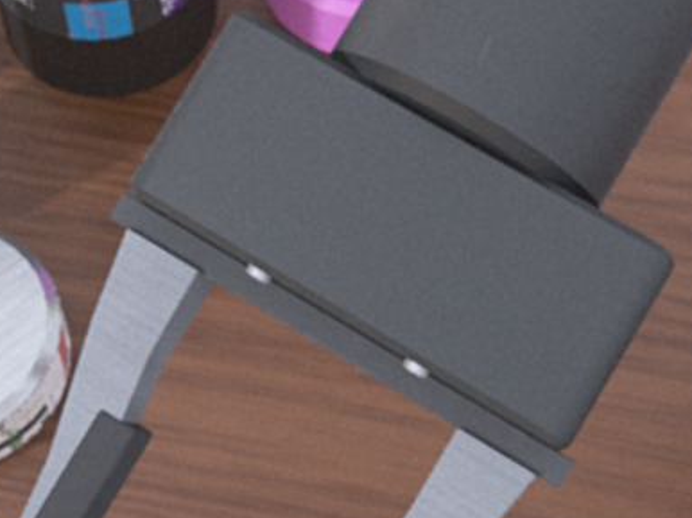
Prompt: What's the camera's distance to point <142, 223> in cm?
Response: Looks like 33.3 cm.

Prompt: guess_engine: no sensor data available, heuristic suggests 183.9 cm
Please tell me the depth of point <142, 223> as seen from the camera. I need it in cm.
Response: Somewhere near 33.3 cm.

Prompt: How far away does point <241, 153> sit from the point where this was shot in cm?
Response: The camera is 32 cm from point <241, 153>.

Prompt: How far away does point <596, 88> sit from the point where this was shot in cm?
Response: I'd estimate 31.3 cm.

